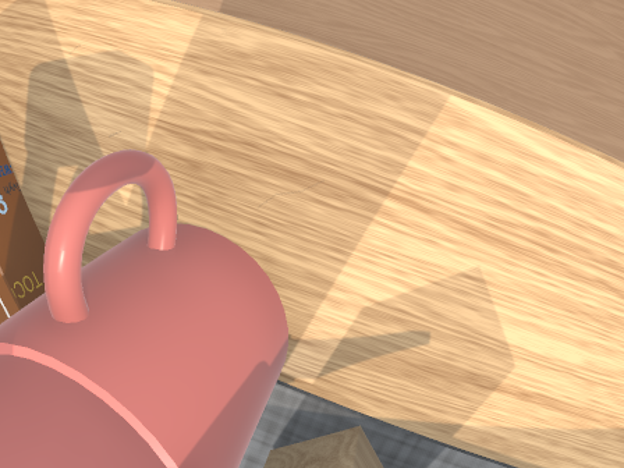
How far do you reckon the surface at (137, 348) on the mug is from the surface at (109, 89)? About 116 millimeters
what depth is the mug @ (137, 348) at About 129 millimeters
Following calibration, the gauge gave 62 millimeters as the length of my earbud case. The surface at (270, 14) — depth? About 760 millimeters
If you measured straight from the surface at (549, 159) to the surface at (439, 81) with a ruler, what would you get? About 605 millimeters
